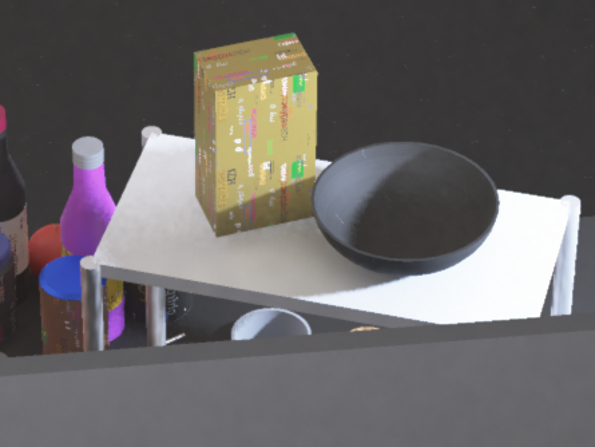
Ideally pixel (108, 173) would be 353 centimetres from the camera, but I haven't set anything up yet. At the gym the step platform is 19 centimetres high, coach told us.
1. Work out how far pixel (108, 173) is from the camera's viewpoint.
455 centimetres
